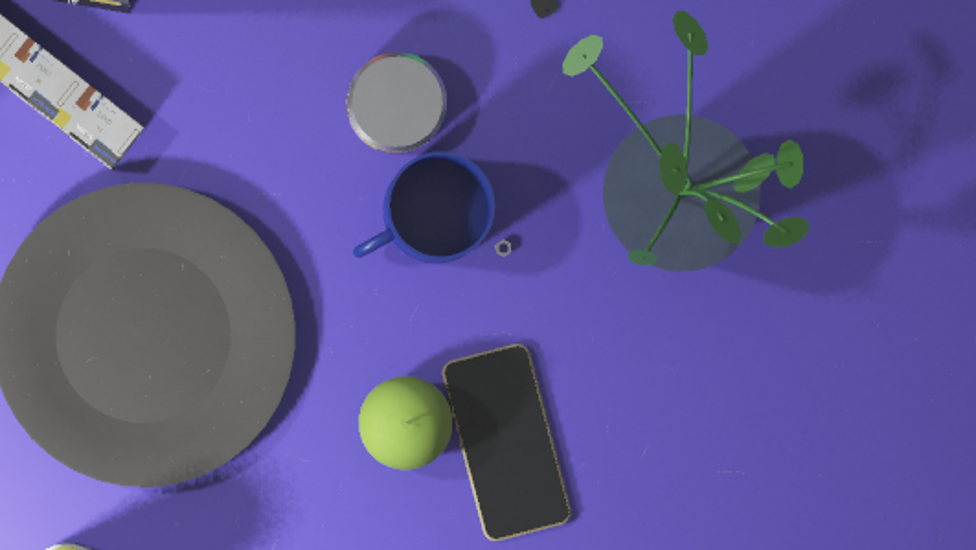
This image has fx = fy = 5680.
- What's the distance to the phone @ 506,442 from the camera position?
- 4.85 m
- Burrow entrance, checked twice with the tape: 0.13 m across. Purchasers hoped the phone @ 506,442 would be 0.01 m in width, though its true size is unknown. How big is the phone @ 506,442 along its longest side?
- 0.16 m
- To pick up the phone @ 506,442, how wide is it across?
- 0.07 m
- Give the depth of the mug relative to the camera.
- 4.86 m
